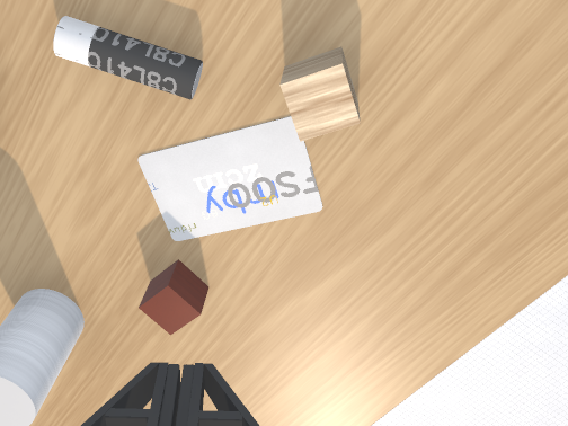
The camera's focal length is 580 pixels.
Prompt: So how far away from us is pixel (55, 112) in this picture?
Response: Roughly 0.289 m.

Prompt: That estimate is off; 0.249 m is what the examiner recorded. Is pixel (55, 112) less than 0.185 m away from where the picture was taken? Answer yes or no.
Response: no

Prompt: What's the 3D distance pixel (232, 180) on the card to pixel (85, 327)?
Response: 0.127 m

